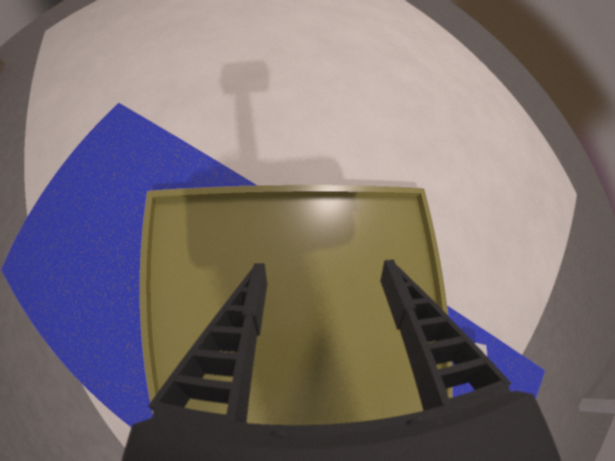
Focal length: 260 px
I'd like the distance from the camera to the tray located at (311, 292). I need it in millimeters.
189 mm
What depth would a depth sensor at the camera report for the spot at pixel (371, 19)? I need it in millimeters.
352 mm
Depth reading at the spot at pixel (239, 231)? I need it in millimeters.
193 mm
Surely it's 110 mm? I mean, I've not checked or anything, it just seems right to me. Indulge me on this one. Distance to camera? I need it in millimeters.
193 mm
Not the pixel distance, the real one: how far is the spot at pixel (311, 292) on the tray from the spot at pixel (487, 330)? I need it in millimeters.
198 mm
